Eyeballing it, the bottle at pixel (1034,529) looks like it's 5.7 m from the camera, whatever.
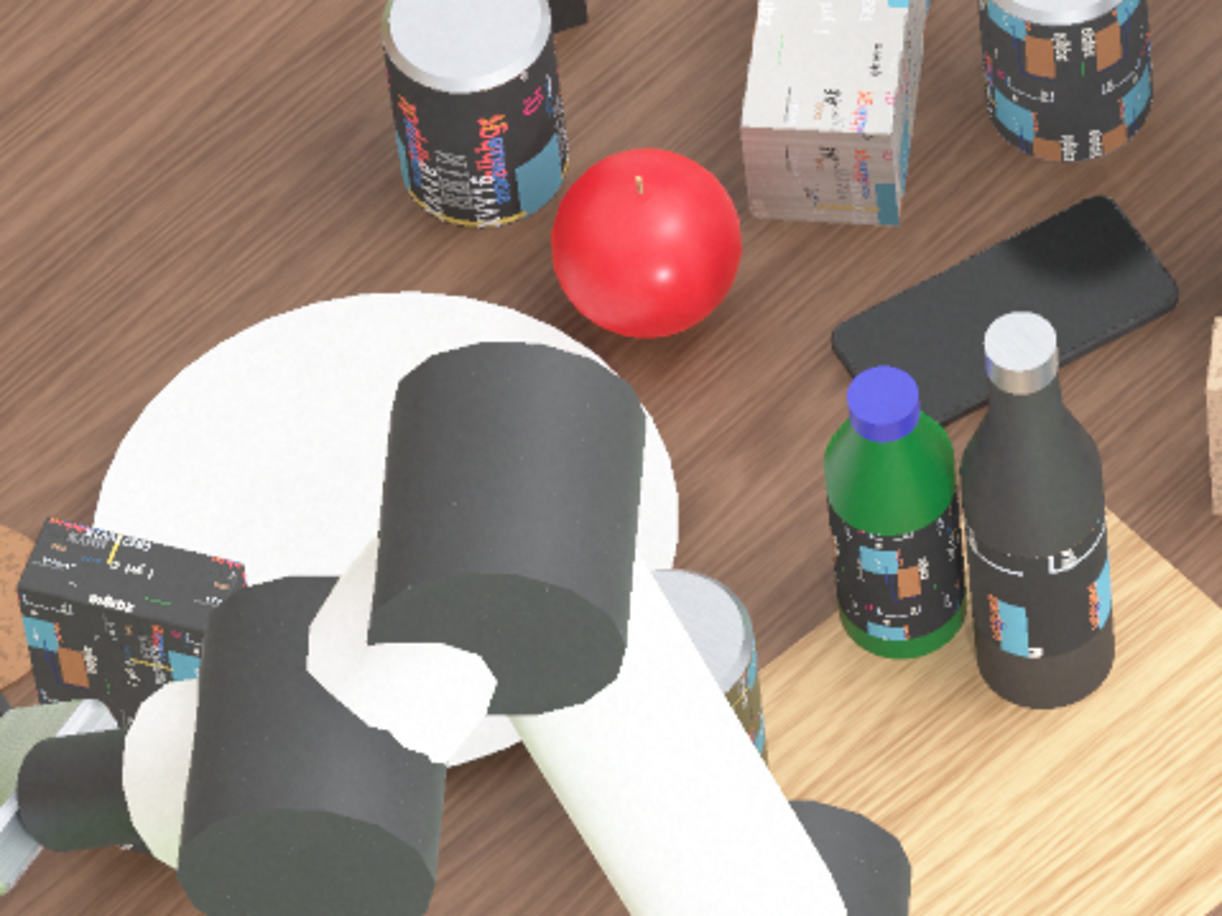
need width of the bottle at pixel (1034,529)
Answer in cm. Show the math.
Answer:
Distance ≈ 522.9 cm
Edge pixels: (965, 516), (1103, 504)
Apparent span = √((1103 - 965)² + (516 - 504)²) = 139 px
Focal length ≈ 12440 px
Real span = distance × apparent span / focal length = 522.9 × 139 / 12440 = 5.8 cm
